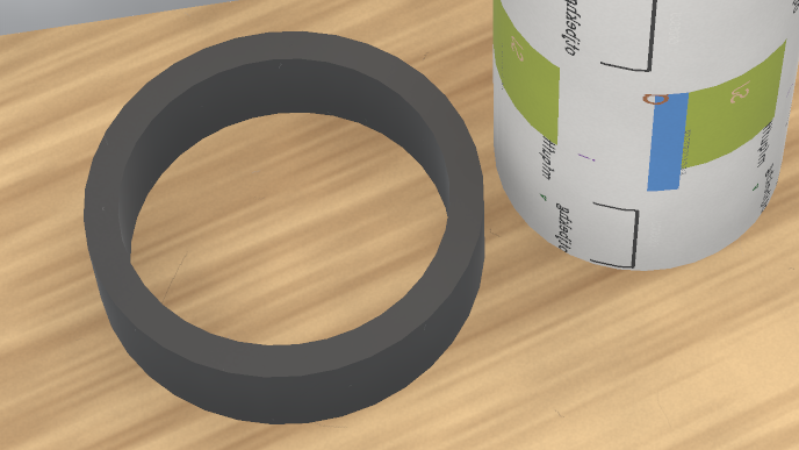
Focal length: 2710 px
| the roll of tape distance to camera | 65.3cm |
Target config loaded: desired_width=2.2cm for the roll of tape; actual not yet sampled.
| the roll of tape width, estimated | 9.1cm |
